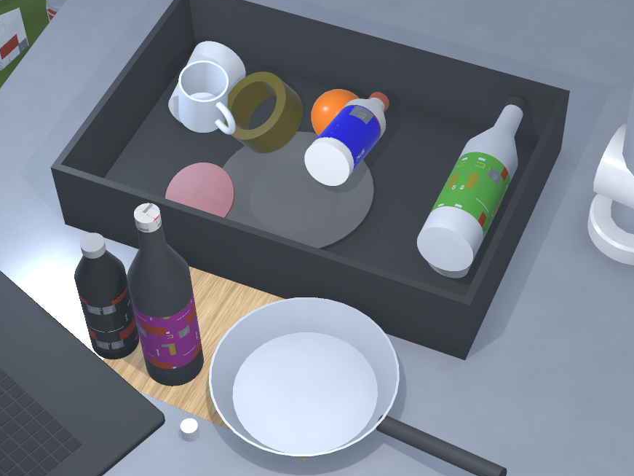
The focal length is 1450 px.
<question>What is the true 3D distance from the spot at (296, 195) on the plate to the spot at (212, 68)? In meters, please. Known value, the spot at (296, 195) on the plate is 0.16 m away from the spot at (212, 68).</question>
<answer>0.16 m</answer>
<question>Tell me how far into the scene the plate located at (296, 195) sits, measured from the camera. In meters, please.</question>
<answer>1.54 m</answer>
